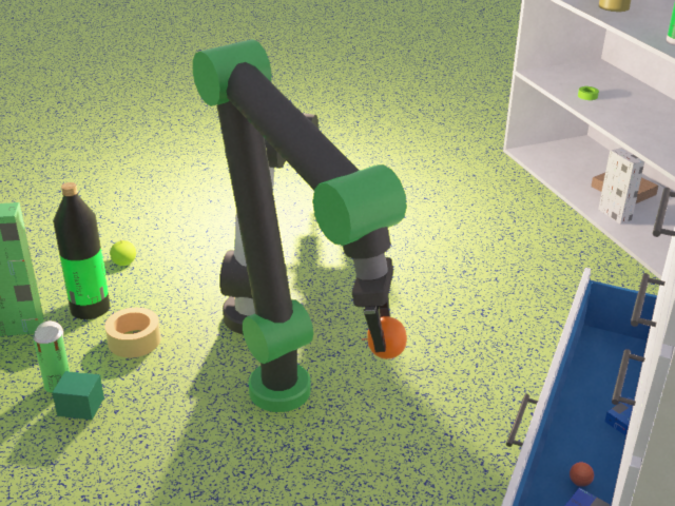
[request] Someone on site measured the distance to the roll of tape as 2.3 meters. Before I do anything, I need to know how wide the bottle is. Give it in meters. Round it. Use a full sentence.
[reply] The bottle measures 0.1 meters across.
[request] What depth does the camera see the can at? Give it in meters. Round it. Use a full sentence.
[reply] Measured from the camera, the can is 2.1 meters away.
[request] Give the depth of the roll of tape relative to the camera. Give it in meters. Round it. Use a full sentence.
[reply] The z-distance from the camera to the roll of tape is 2.3 meters.
